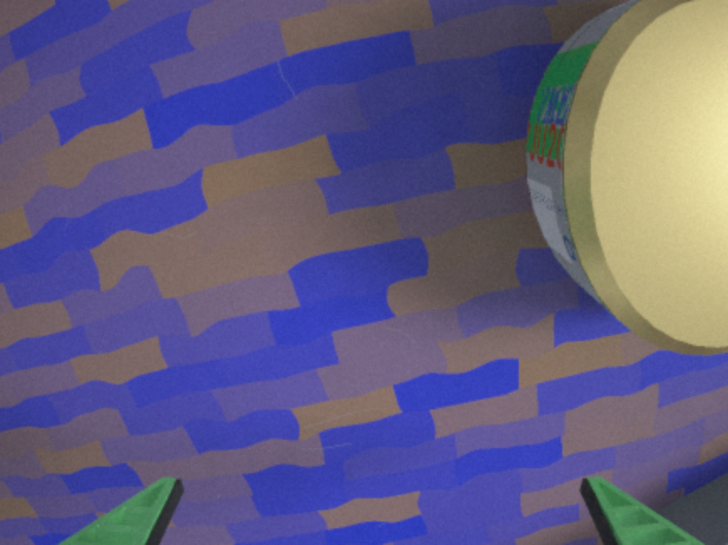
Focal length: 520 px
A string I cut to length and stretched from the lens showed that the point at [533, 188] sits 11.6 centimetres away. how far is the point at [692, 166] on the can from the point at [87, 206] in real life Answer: 14.5 centimetres
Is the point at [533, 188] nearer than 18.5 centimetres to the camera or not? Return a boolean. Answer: True
